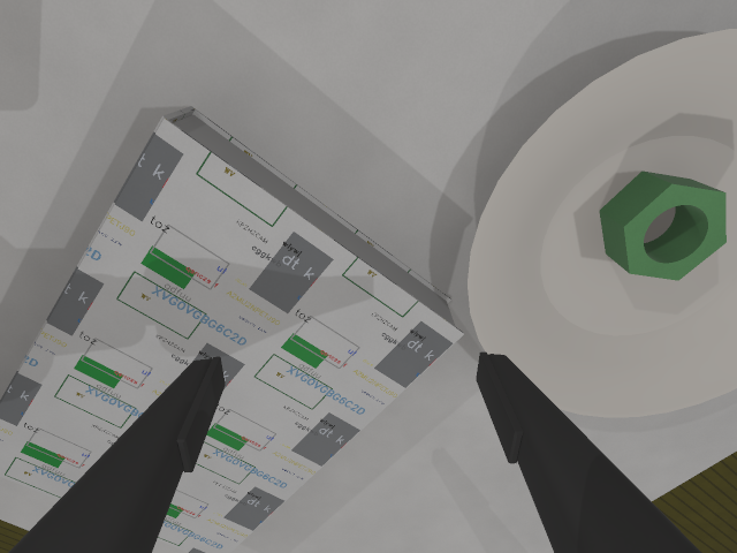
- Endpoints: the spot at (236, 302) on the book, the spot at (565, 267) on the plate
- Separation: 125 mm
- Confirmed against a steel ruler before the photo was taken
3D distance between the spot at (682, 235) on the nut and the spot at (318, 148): 134 mm
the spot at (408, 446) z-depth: 222 mm
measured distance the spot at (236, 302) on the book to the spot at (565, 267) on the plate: 125 mm
